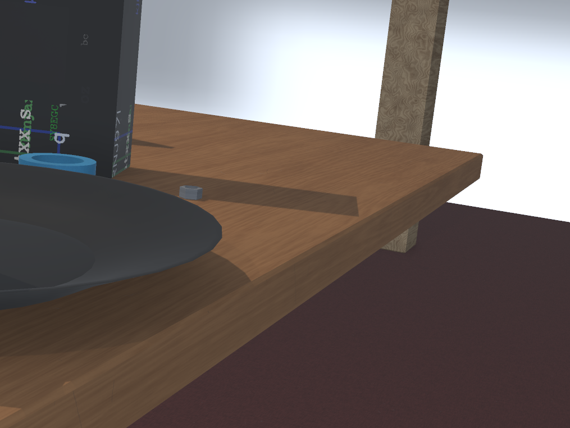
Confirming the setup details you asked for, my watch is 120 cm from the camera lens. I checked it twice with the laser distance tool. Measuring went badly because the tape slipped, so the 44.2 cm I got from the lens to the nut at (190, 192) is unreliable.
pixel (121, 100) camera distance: 64.4 cm.
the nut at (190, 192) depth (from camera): 59.7 cm.
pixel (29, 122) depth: 63.6 cm.
